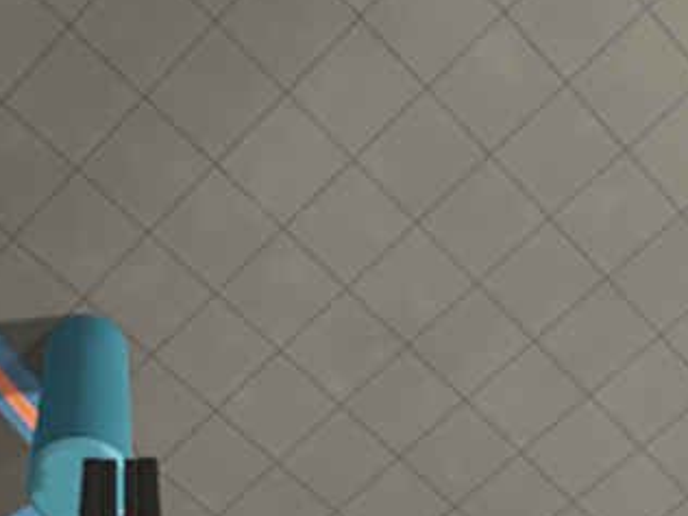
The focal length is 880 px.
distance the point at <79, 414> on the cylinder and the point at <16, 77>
The distance is about 85 mm.
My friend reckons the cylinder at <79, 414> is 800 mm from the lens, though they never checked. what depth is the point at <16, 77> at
It's about 201 mm away.
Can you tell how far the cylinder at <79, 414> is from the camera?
I'd estimate 175 mm.
